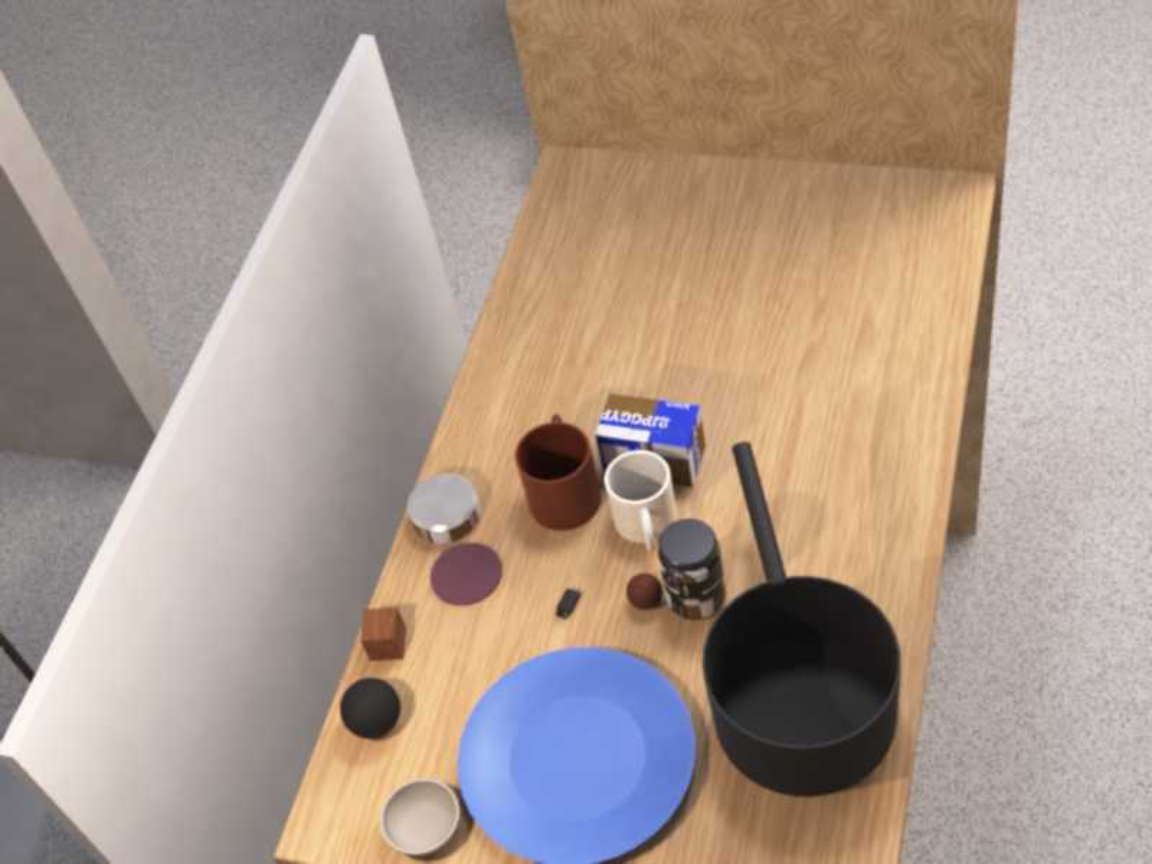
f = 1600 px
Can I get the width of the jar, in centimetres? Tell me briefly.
Close to 7 centimetres.
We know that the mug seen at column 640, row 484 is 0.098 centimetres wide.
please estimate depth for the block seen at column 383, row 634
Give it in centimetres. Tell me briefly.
Approximately 180 centimetres.
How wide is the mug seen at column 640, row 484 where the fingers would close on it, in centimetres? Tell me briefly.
Roughly 7 centimetres. The 0.098 centimetres figure must have the wrong number or unit.
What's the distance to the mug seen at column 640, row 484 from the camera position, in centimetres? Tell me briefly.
It's 191 centimetres away.
